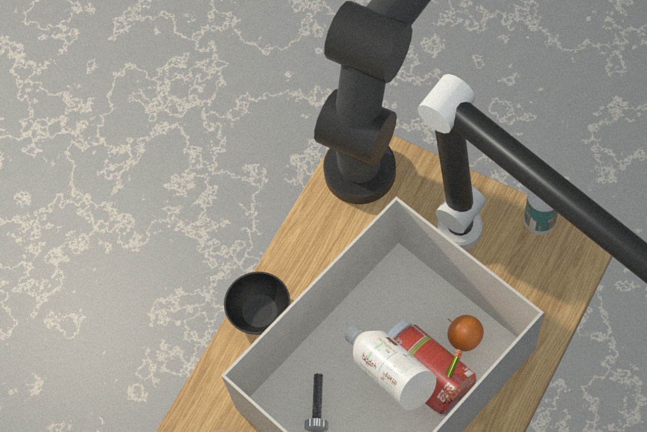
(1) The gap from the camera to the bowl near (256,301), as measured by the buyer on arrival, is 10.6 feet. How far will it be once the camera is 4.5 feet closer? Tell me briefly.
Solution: That would be 6.1 feet.
